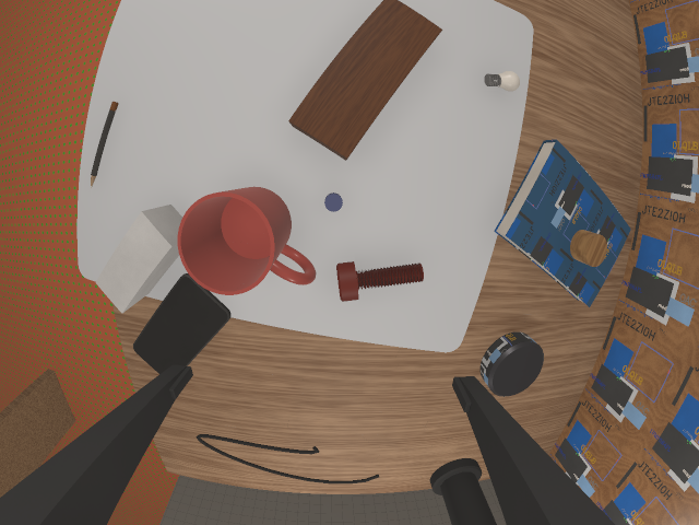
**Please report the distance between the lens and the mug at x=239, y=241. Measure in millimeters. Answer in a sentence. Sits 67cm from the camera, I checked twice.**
It's 670 mm, as stated.

